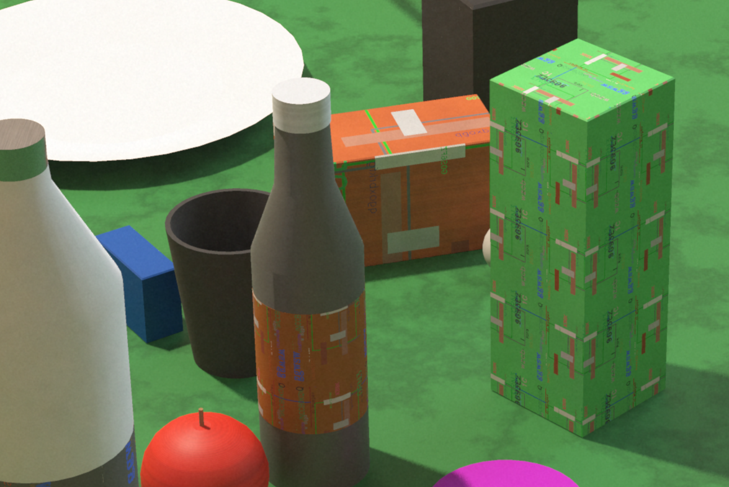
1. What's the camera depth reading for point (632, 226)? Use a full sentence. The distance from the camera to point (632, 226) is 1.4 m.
Seen from the camera, point (632, 226) lies at a depth of 1.4 m.
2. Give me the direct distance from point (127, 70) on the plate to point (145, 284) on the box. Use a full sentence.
From point (127, 70) on the plate to point (145, 284) on the box it is 0.32 m.
